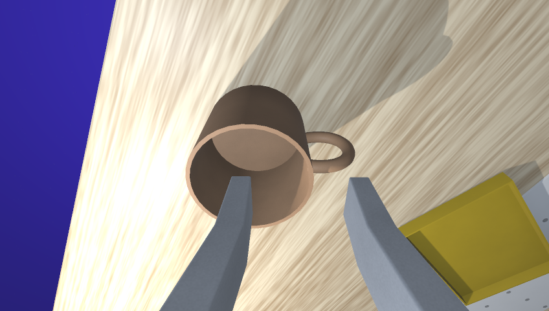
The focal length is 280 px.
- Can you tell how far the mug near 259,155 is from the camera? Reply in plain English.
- The range from the camera to the mug near 259,155 is 0.281 m.
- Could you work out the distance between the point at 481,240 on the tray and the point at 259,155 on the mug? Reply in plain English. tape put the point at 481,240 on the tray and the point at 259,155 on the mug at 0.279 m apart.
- Taking depth into account, the point at 481,240 on the tray and the point at 259,155 on the mug are 0.279 m apart.
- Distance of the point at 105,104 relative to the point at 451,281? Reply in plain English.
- As the crow flies, the point at 451,281 to the point at 105,104 is 0.447 m.
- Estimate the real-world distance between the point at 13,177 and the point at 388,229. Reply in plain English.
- Going straight from the point at 13,177 to the point at 388,229 covers 1.65 m.
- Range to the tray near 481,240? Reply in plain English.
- Measured from the camera, the tray near 481,240 is 0.329 m away.
